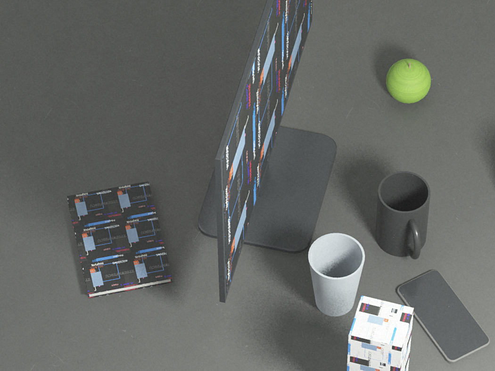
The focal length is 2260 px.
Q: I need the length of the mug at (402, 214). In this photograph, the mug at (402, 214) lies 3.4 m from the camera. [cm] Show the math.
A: Distance = 340.0 cm (your figure)
Edges: (398, 256), (406, 171)
Apparent size = sqrt((406 - 398)^2 + (256 - 171)^2) = 85 px
Actual size = distance * apparent size / focal length = 340.0 * 85 / 2260 = 12.8 cm
